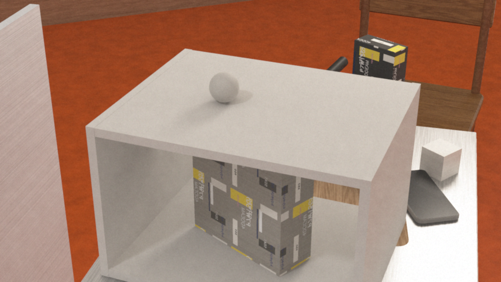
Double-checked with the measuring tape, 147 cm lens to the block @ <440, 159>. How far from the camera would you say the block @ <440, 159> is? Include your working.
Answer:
Depth = 147.0 cm, as given
There's nothing to calculate: the depth is 147.0 cm.
